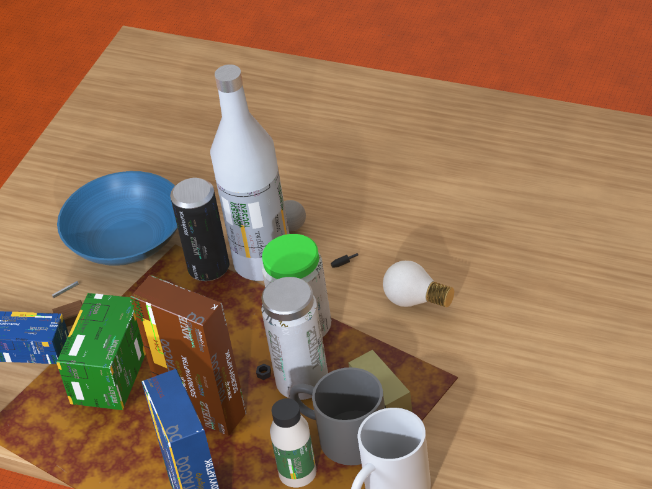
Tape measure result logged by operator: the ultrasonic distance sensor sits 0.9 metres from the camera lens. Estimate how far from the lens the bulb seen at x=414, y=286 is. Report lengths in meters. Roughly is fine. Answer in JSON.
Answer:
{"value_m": 2}
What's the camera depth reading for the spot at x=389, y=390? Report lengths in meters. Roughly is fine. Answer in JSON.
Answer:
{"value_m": 1.9}
